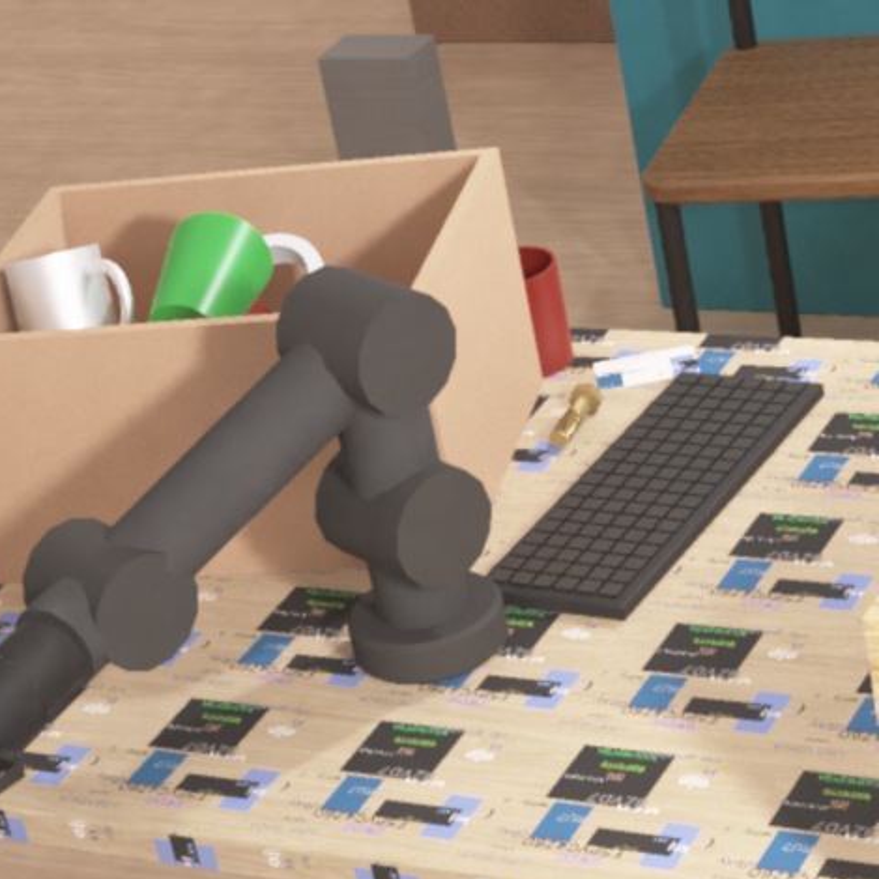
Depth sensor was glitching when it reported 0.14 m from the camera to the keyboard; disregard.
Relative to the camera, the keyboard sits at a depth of 2.57 m.
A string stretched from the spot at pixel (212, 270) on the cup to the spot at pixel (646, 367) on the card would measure 0.41 m.
